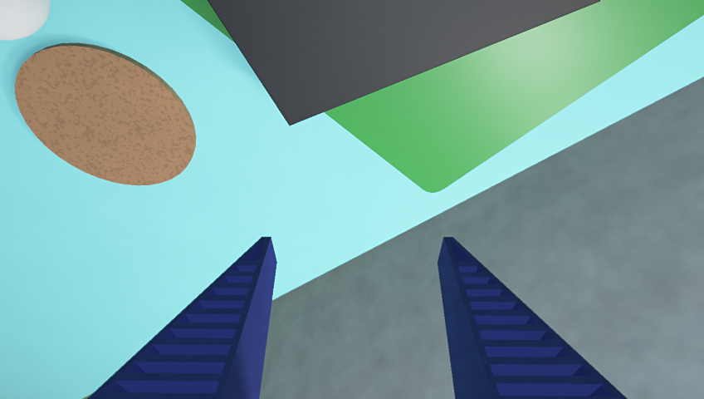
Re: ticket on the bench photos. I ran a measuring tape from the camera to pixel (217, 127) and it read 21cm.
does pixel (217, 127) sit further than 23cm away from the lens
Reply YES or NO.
NO.
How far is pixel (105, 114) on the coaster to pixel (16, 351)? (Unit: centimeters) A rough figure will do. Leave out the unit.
35
